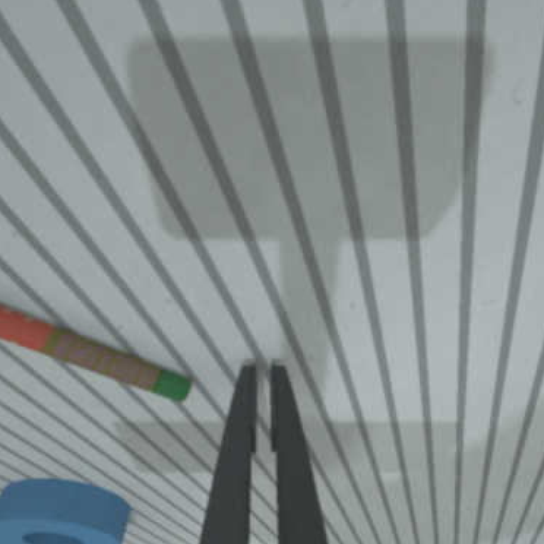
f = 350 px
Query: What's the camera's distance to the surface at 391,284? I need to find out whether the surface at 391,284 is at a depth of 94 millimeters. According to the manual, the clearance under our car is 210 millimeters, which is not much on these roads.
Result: 100 millimeters.
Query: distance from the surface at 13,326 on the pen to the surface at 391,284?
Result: 109 millimeters.
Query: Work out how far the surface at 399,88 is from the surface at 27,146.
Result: 79 millimeters.
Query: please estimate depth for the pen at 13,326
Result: 98 millimeters.
